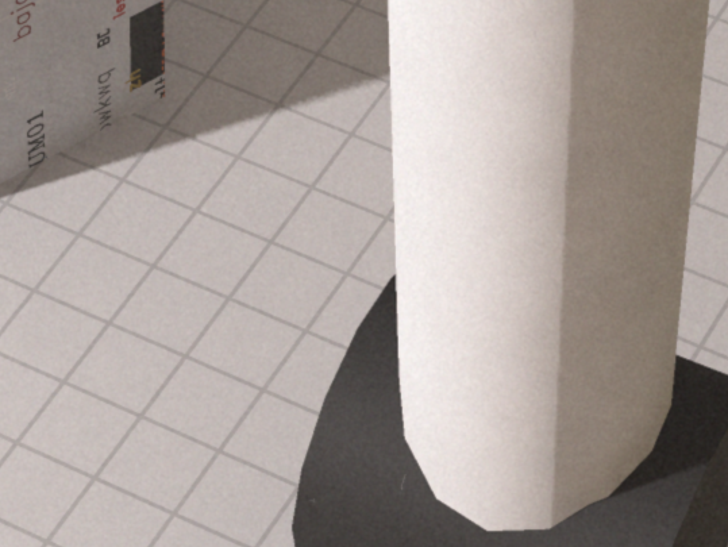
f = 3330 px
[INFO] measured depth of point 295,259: 111.9 cm
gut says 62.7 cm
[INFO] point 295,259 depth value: 111.9 cm
